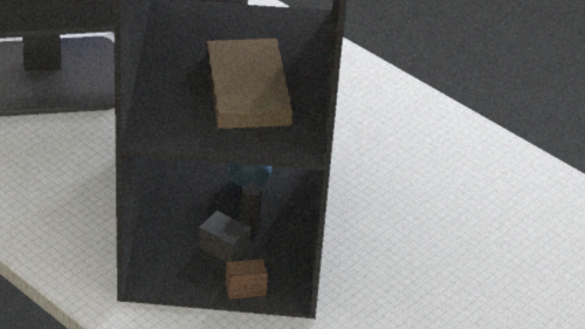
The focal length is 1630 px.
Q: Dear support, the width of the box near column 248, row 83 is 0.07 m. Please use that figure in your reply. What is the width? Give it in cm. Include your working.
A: Actual size = 7.0 cm (given)
No estimate is needed, so the answer is 7.0 cm.
